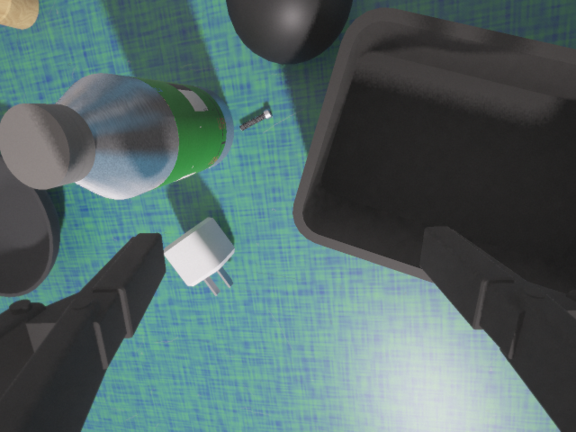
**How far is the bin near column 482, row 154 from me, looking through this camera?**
218 mm

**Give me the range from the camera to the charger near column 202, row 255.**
232 mm

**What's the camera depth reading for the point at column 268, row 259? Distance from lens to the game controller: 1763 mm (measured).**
266 mm

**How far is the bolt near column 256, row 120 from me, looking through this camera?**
235 mm

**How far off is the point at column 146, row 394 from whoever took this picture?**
328 mm

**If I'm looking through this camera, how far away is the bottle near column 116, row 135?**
140 mm

